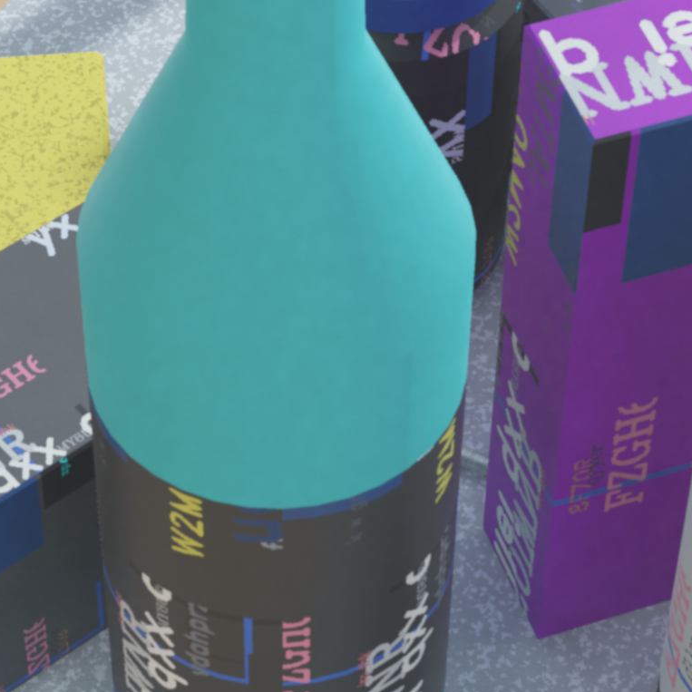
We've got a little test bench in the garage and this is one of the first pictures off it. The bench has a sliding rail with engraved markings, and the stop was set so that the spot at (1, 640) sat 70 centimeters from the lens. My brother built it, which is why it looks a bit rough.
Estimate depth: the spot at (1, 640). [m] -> 0.7 m
